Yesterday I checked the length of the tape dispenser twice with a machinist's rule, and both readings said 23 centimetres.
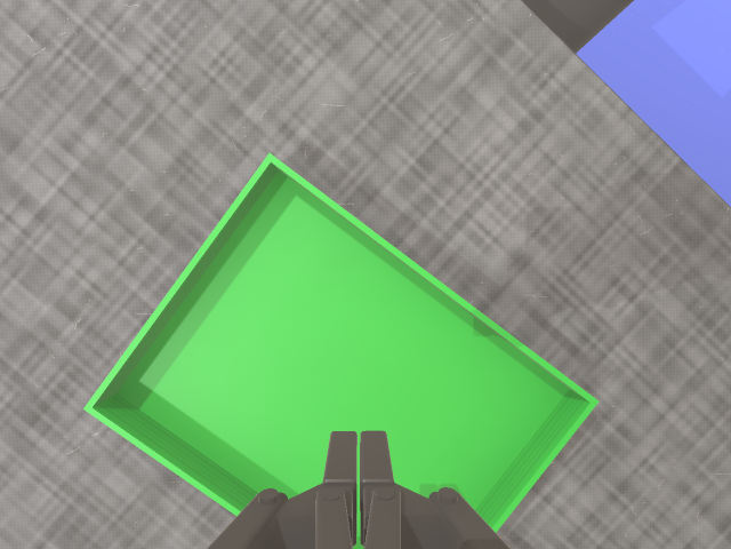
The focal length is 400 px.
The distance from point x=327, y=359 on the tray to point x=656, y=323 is 19 centimetres.
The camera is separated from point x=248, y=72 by 21 centimetres.
